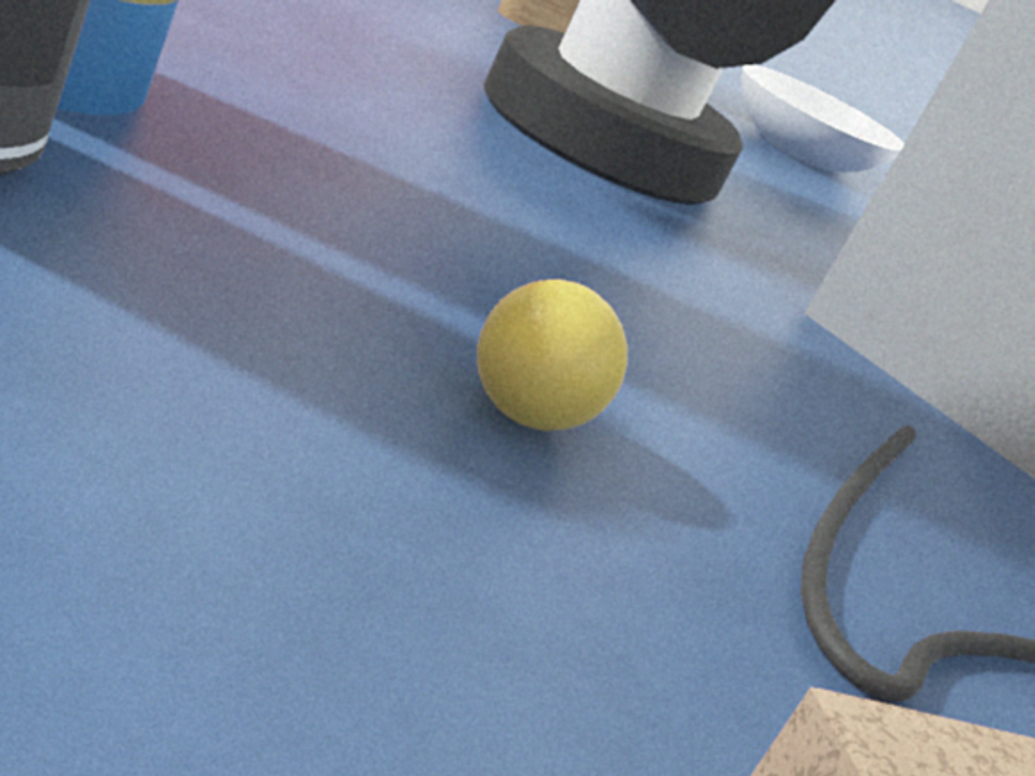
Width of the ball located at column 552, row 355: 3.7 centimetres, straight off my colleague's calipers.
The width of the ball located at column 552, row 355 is 3.7 centimetres.
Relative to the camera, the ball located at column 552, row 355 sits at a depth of 34.9 centimetres.
